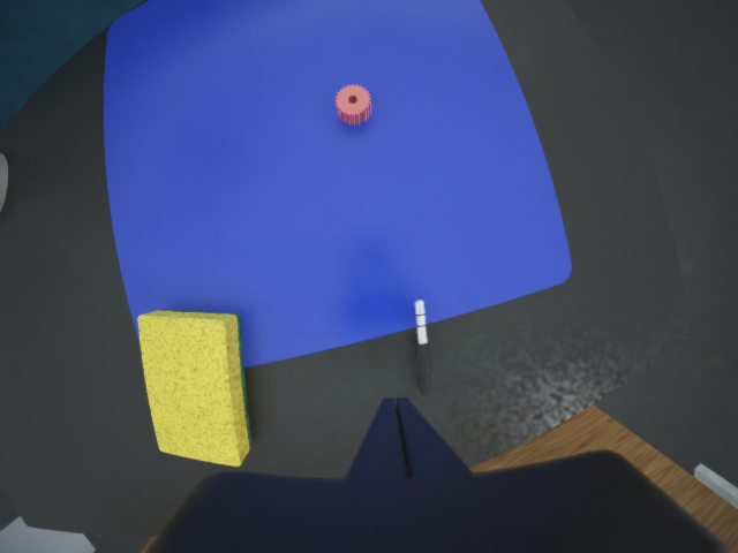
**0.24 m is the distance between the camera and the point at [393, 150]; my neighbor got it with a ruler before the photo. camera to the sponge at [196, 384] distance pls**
Depth: 0.218 m.

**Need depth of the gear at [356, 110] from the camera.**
That's 0.218 m.

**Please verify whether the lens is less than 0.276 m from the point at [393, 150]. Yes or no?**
Yes.

